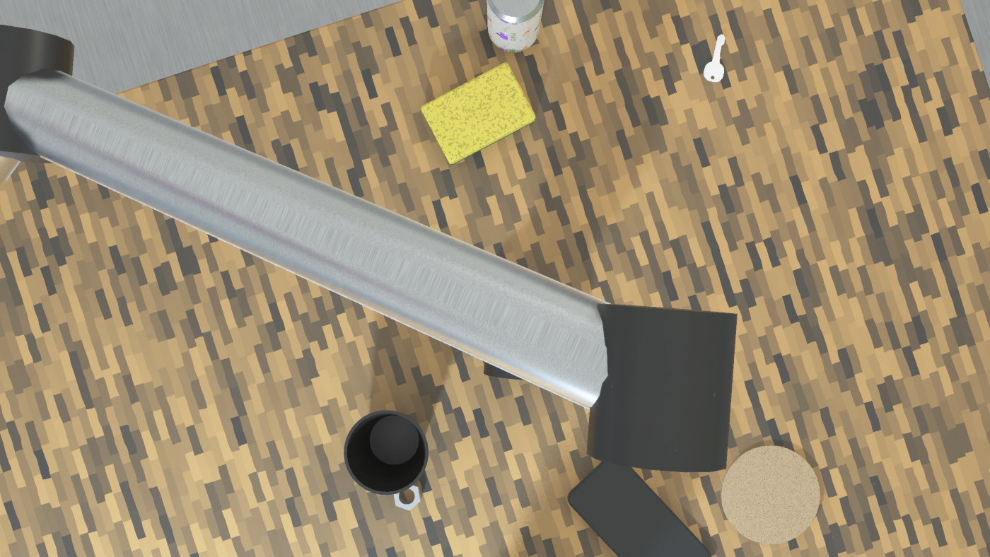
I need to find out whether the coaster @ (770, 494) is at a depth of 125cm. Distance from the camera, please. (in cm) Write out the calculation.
True span ≈ 10.2 cm
Edges: (735, 459), (805, 529)
Span in pixels = √((805 − 735)² + (529 − 459)²) = 99 px
Focal length ≈ 1060 px
Distance = focal length × true span / span in pixels = 1060 × 10.2 / 99 = 109.2 cm
